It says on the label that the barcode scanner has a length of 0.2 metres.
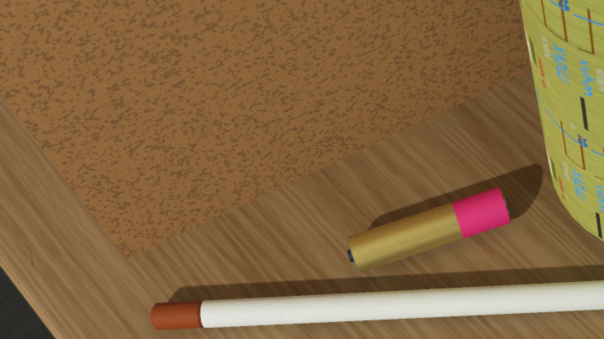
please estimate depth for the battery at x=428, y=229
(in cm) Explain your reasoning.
Real span ≈ 4.5 cm
Edges: (348, 256), (506, 204)
Apparent span = √((506 - 348)² + (256 - 204)²) = 166 px
Focal length ≈ 1450 px
Distance = focal length × real span / apparent span = 1450 × 4.5 / 166 = 39.3 cm
